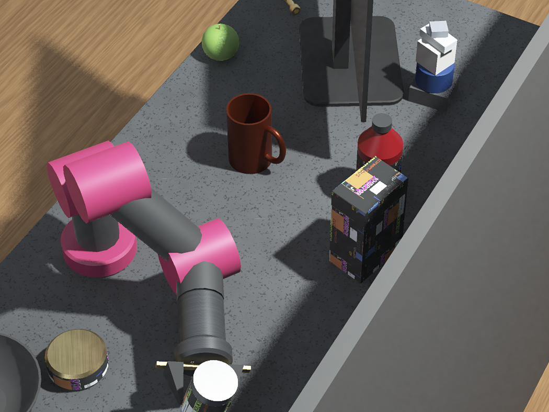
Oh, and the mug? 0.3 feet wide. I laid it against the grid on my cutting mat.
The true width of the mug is 0.3 feet.
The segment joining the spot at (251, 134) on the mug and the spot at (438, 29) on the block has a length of 1.3 feet.
